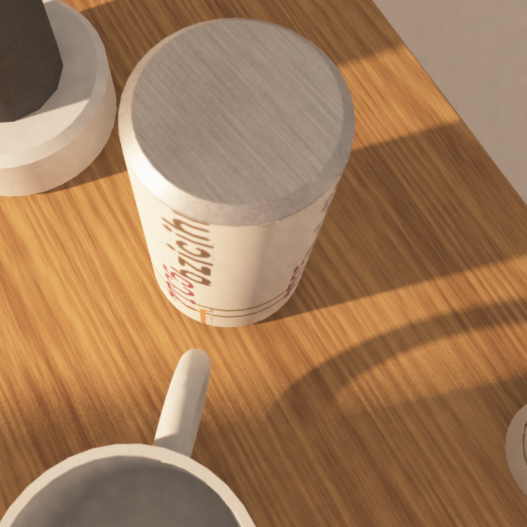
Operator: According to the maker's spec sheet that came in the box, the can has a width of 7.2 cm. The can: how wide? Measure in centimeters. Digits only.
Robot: 7.2
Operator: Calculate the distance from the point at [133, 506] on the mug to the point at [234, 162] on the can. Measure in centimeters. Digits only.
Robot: 16.9
